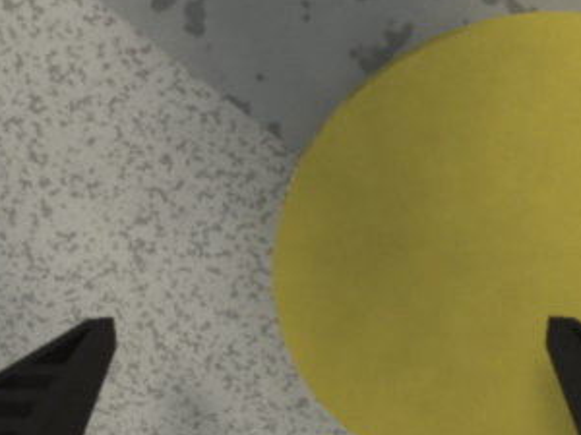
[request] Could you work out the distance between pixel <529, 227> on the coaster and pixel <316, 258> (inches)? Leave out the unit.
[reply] 1.4
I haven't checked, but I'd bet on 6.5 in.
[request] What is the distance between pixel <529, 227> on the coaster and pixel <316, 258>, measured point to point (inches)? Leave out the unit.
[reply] 1.4
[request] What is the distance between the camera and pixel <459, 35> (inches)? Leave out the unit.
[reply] 4.2
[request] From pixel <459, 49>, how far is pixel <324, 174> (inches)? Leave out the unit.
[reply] 1.1
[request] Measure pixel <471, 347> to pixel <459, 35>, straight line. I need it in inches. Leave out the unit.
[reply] 2.1
